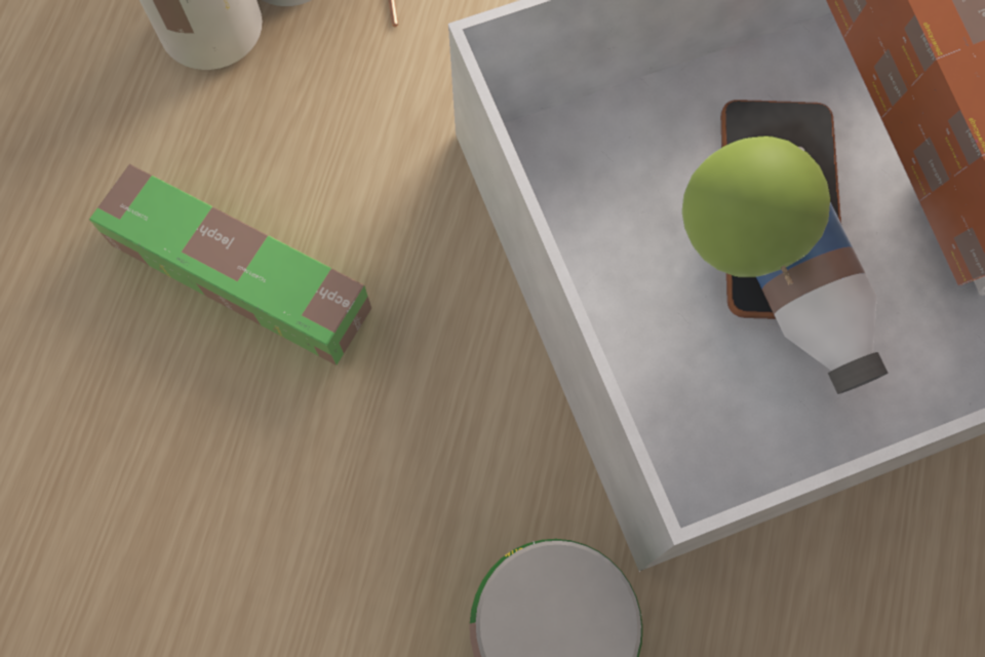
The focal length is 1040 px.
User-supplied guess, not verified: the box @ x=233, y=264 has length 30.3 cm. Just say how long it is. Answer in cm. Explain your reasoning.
Depth ≈ 61.8 cm
Endpoints: (107, 196), (357, 329)
Size in the image = √((357 - 107)² + (329 - 196)²) = 283 px
Real size = depth × size in the image / focal length = 61.8 × 283 / 1040 = 16.8 cm
